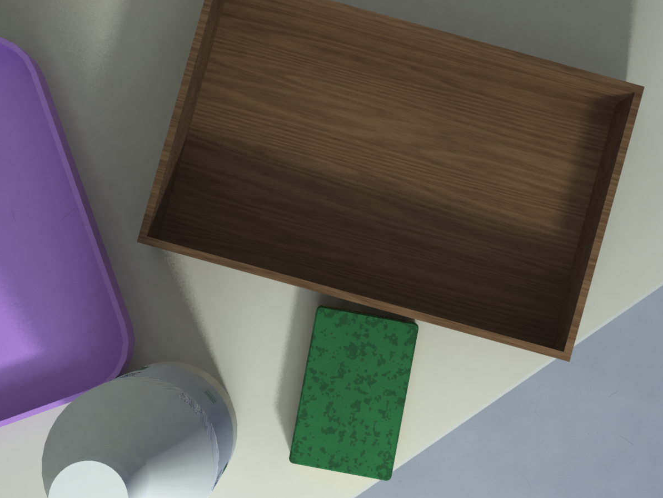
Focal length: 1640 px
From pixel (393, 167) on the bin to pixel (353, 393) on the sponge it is 13 cm.
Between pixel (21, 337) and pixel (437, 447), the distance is 68 cm.
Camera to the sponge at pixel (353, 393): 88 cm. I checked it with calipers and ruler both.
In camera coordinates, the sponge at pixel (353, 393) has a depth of 88 cm.
